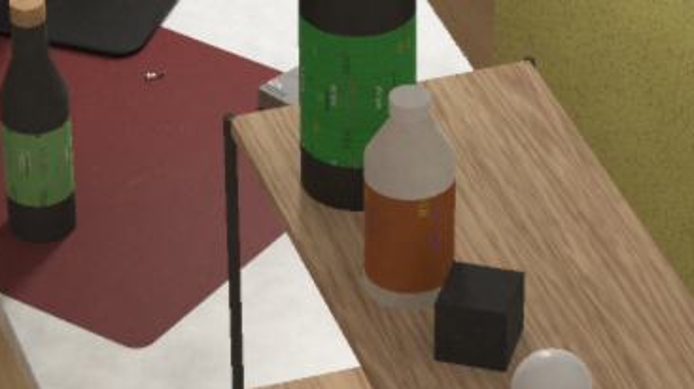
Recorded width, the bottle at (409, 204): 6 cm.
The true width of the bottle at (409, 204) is 6 cm.
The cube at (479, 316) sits 241 cm from the camera.
